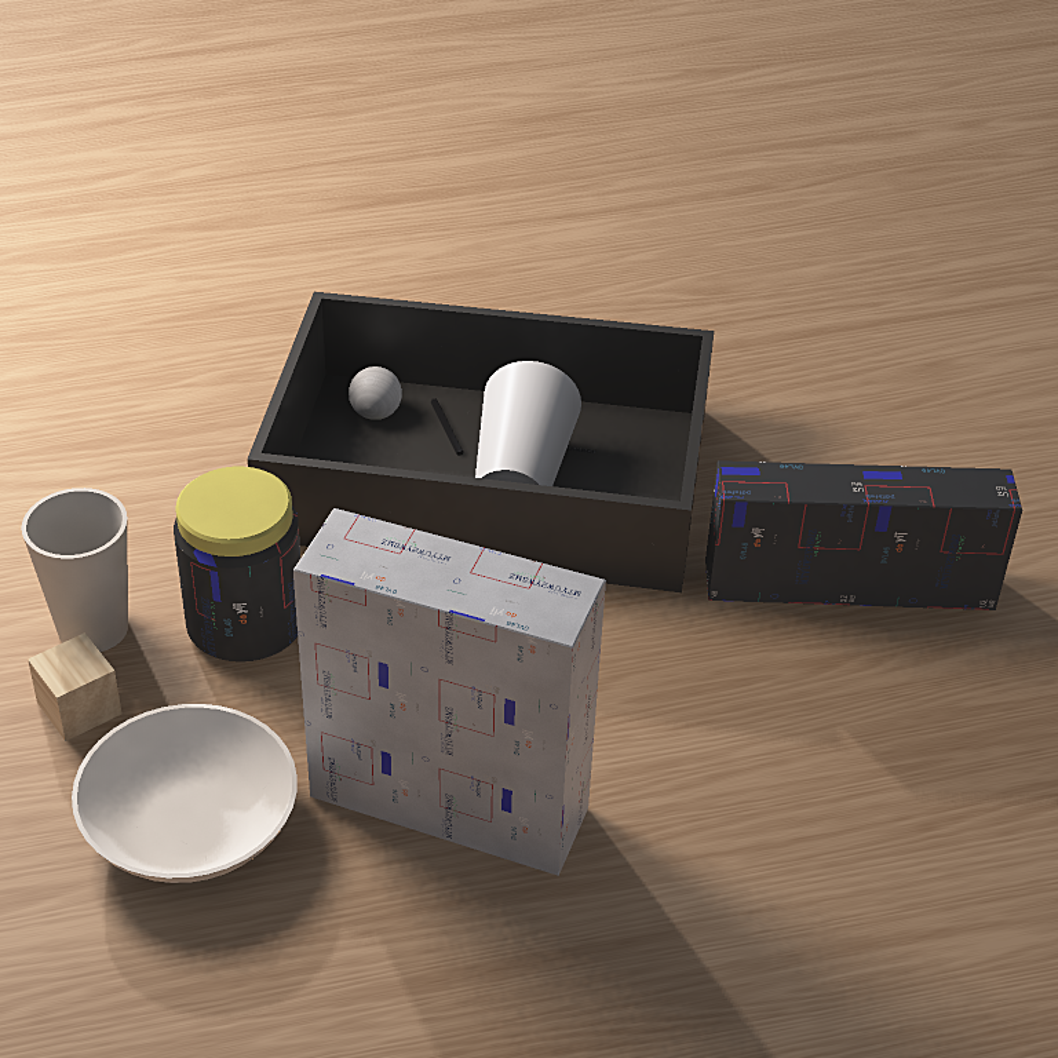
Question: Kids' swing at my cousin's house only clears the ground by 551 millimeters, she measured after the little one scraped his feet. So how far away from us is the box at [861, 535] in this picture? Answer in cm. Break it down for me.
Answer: True size ≈ 9.8 cm
Opposite edges: (861, 605), (865, 464)
Size in pixels = √((865 - 861)² + (605 - 464)²) = 141 px
Focal length ≈ 1900 px
Distance = focal length · true size / size in pixels = 1900 · 9.8 / 141 = 132.1 cm
